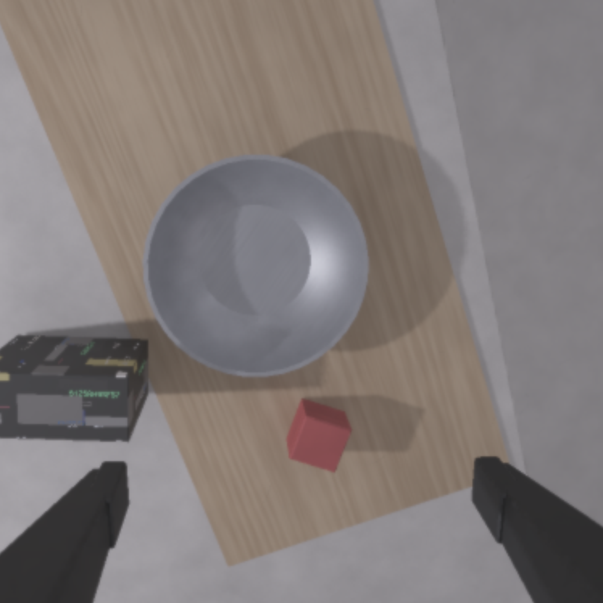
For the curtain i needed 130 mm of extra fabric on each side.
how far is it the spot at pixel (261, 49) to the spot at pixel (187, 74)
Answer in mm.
49 mm.

